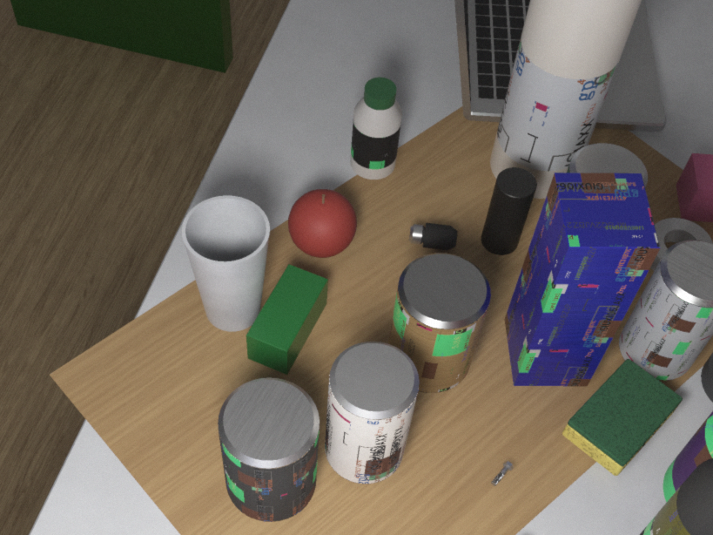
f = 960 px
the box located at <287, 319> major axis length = 3.6 inches
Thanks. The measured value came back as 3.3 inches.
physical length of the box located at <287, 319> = 3.3 inches
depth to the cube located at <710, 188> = 32.5 inches
